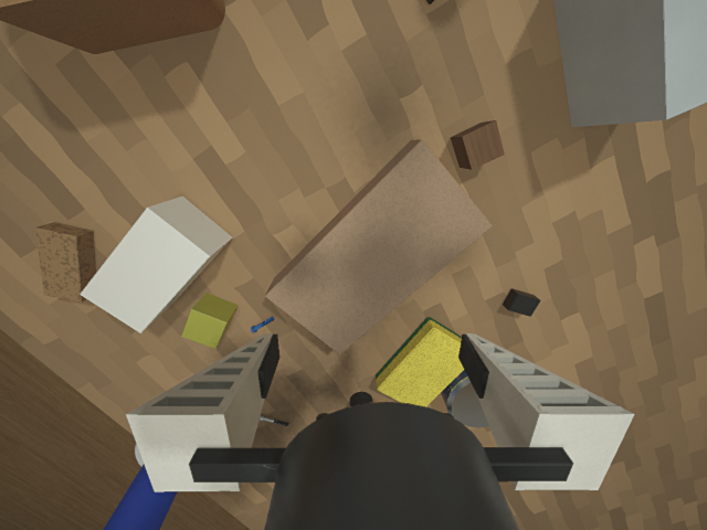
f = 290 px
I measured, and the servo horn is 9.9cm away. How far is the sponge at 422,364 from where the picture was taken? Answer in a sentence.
The sponge at 422,364 sits about 32cm away.
